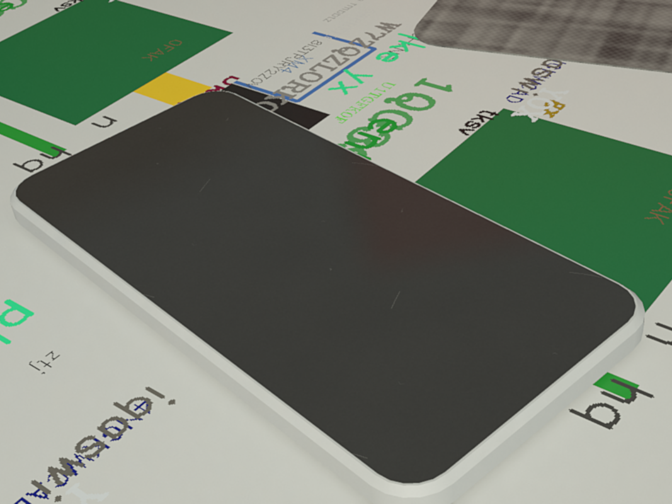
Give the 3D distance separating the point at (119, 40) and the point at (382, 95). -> 0.108 metres
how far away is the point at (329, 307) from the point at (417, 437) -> 0.043 metres
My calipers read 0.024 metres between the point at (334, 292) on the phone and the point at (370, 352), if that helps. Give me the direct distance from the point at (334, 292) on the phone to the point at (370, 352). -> 0.024 metres
